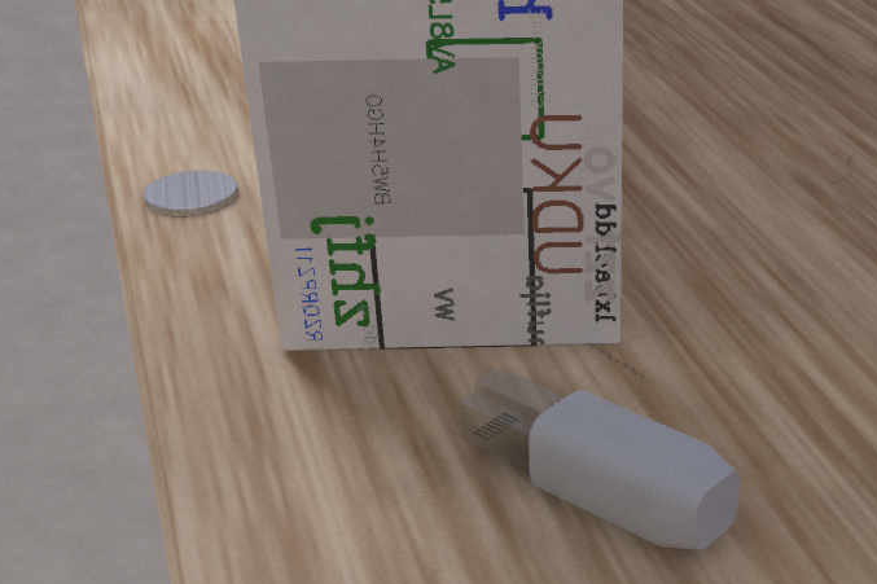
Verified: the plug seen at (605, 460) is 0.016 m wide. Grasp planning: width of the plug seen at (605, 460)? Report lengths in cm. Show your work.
Actual span ≈ 1.6 cm (as stated)
Answer: 1.6 cm
